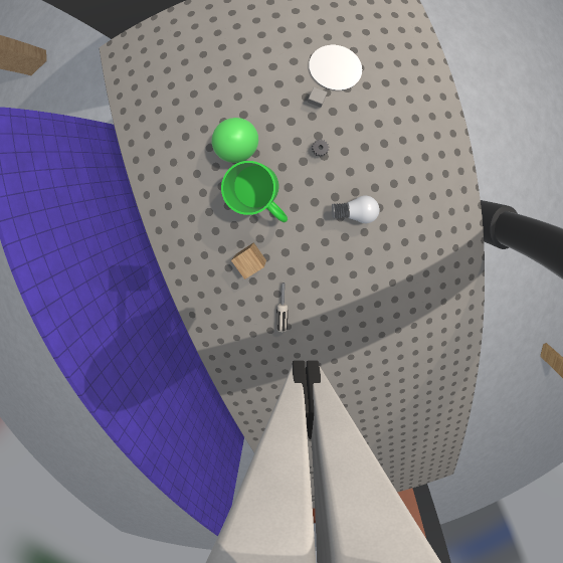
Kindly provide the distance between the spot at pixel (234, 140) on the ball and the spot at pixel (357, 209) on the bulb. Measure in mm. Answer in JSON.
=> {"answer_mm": 213}
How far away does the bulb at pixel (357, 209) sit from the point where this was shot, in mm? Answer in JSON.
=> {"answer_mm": 419}
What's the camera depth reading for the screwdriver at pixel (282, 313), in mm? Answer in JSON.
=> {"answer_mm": 510}
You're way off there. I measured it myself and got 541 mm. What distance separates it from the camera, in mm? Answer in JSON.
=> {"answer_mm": 541}
